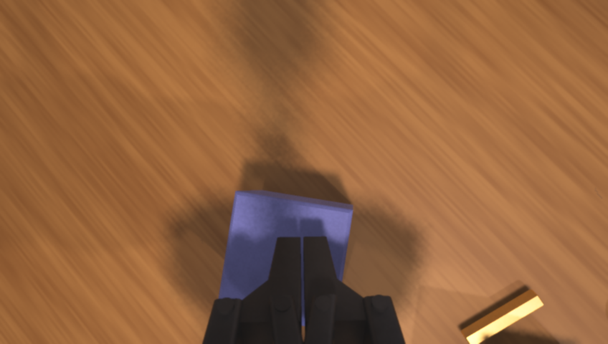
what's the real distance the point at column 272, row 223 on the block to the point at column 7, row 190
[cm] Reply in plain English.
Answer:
Close to 16.2 centimetres.
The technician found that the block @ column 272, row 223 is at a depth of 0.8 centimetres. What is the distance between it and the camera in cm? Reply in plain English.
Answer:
It looks closer to 14.3 centimetres, so I'd double-check that 0.8 centimetres.
